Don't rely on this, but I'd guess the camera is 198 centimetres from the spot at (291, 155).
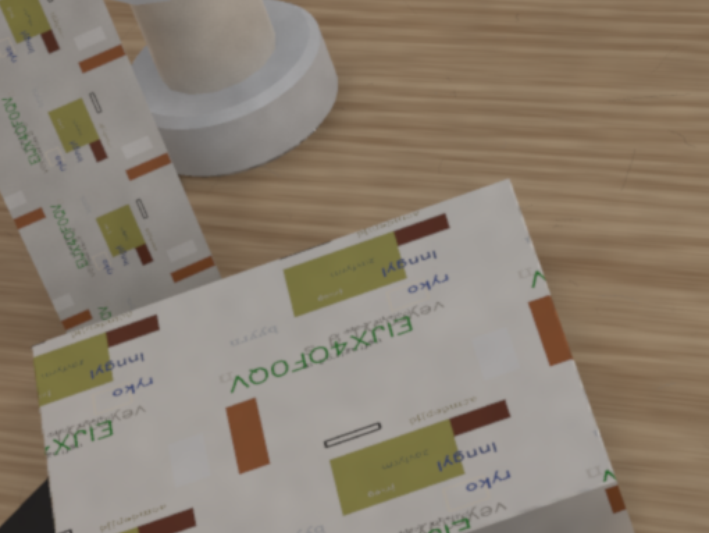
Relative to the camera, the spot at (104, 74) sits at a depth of 132 centimetres.
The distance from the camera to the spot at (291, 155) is 146 centimetres.
